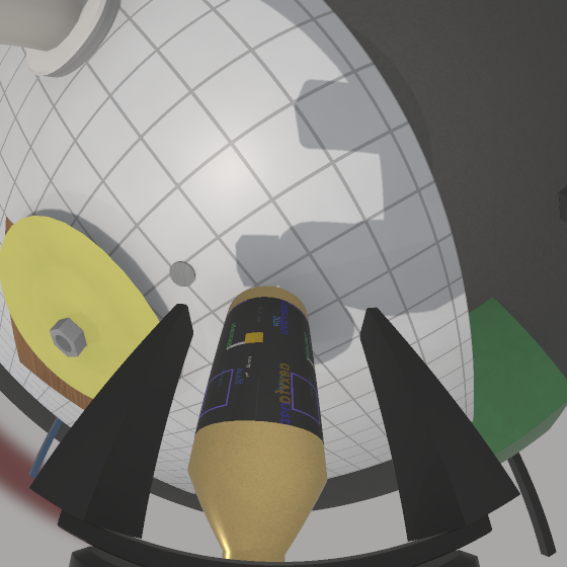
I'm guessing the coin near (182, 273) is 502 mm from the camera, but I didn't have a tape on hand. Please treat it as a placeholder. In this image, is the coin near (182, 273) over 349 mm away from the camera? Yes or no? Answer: no
